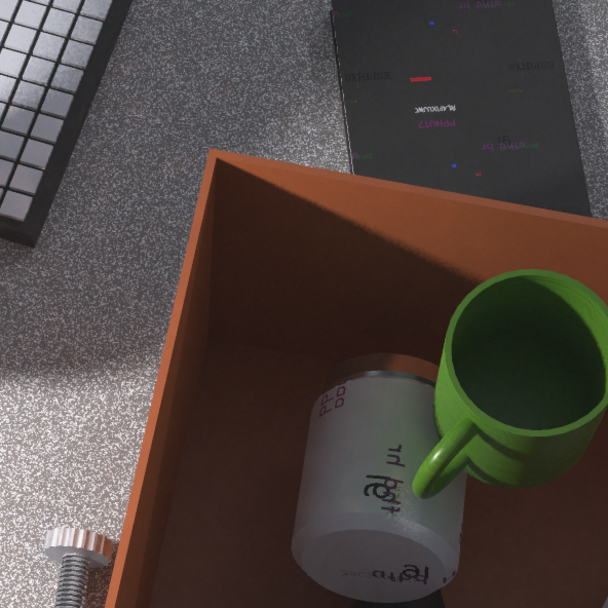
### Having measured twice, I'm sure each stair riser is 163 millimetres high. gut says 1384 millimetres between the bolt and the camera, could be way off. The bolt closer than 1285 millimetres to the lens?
yes

